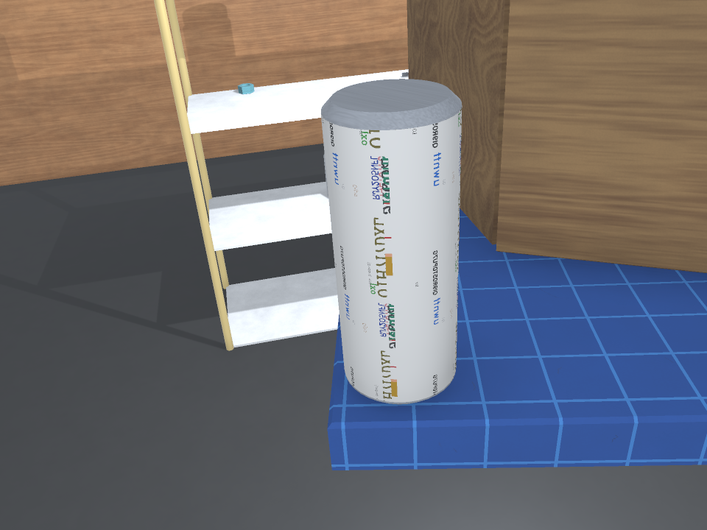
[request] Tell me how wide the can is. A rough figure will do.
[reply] about 0.05 m
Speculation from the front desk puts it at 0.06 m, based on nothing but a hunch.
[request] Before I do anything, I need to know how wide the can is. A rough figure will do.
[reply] about 0.05 m
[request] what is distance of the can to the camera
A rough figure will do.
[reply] about 0.24 m
